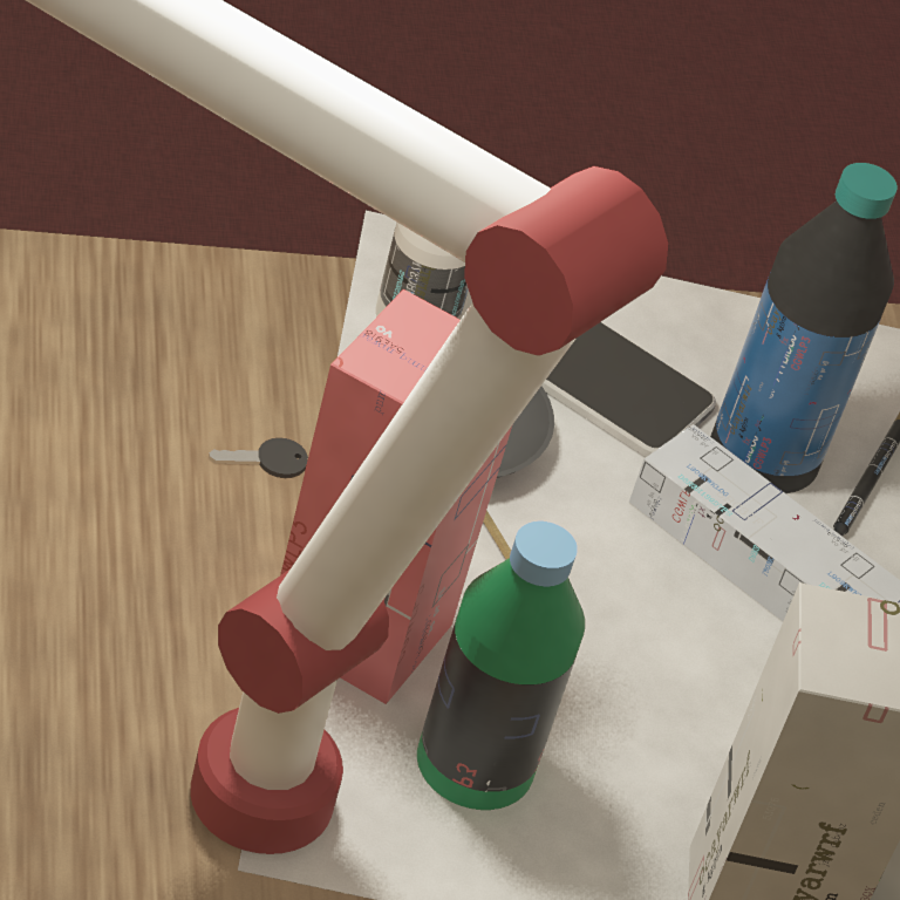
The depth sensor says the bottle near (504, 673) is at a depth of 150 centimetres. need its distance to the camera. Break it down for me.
Depth = 150.0 cm (your figure)
There's nothing to calculate: the depth is 150.0 cm.
